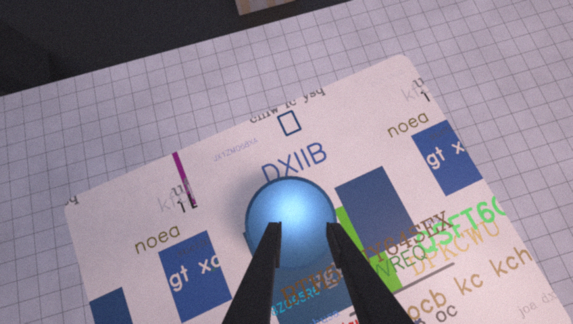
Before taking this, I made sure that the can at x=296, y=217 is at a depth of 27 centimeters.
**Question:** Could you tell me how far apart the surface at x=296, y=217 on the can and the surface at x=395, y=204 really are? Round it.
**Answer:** 14 centimeters

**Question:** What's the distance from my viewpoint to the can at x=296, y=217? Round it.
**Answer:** 27 centimeters

